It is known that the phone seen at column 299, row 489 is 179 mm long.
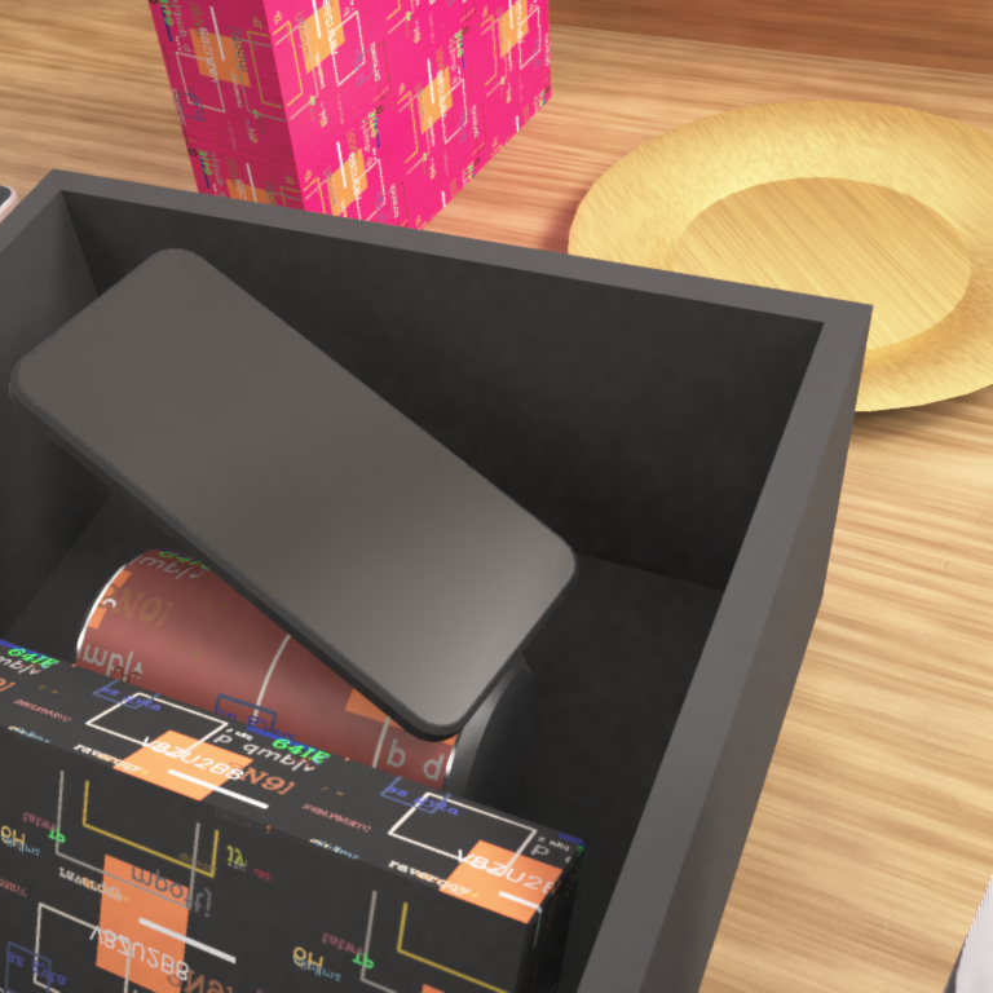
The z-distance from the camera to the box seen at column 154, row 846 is 372 mm.
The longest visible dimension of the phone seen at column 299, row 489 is 179 mm.
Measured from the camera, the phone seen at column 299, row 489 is 433 mm away.
